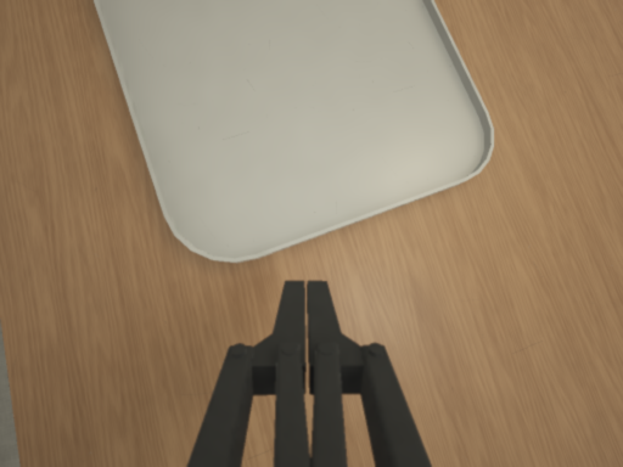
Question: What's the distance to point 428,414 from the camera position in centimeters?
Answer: About 18cm.

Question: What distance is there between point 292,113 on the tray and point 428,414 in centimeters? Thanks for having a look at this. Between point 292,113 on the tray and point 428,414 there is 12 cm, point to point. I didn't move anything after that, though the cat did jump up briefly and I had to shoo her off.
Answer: 12cm.

